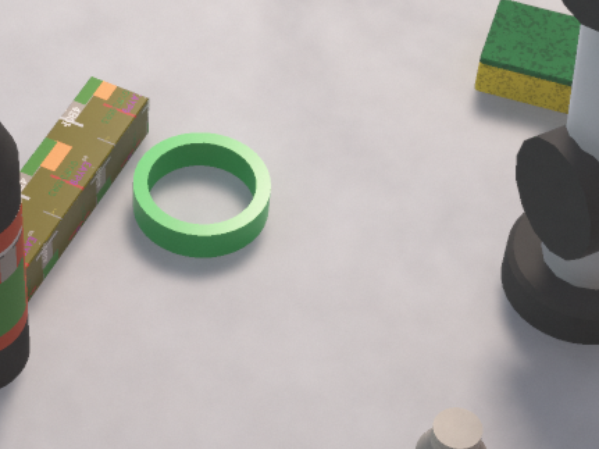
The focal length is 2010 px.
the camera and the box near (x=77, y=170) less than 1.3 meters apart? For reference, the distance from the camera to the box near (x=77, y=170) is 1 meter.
Yep.
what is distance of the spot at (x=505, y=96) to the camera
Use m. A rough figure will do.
1.1
